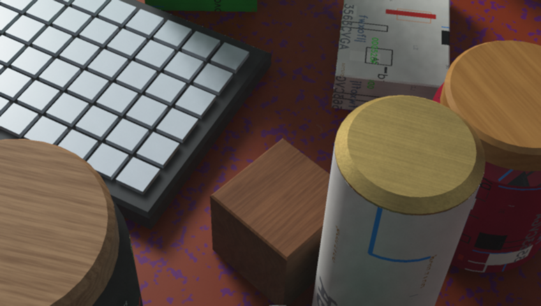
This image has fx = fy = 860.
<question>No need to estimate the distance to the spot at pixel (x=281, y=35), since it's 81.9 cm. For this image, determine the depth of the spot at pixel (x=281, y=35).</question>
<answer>81.9 cm</answer>
